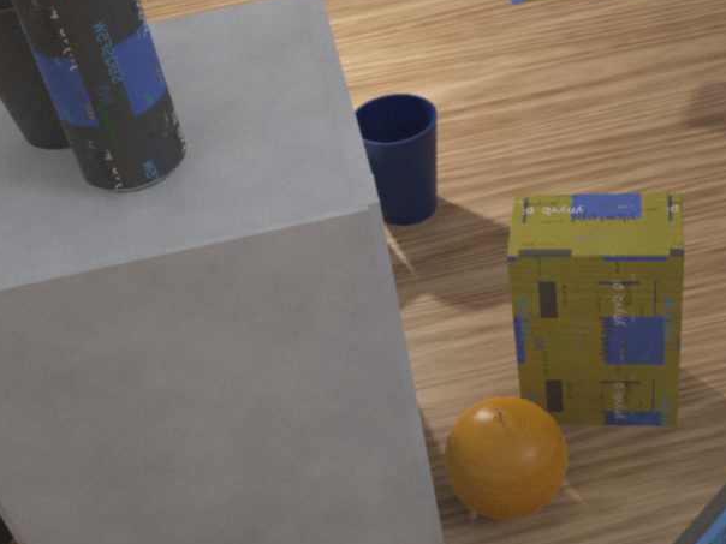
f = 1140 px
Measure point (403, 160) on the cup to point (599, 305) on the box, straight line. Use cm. Approximately 28.3 centimeters.
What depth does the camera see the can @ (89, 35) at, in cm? Approximately 50.7 centimeters.
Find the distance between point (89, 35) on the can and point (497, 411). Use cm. Approximately 36.9 centimeters.
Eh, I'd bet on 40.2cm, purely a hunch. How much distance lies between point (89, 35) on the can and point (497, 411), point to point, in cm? Approximately 36.9 centimeters.
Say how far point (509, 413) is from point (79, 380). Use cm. Approximately 29.4 centimeters.
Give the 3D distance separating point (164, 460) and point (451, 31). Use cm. Approximately 77.8 centimeters.
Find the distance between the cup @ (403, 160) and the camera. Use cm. Approximately 96.6 centimeters.
